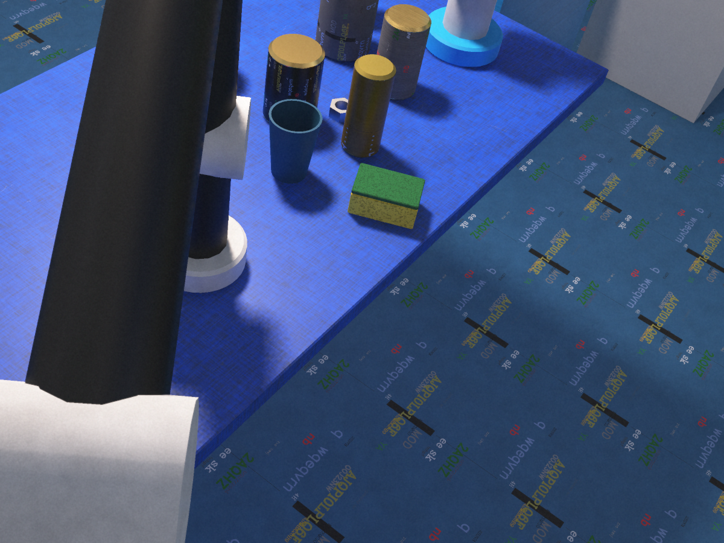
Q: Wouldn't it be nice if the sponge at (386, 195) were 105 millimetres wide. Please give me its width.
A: 85 millimetres
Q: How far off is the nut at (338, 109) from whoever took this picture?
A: 1252 millimetres
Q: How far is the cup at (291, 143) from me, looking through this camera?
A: 1102 millimetres
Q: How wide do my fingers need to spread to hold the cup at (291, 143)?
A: 57 millimetres
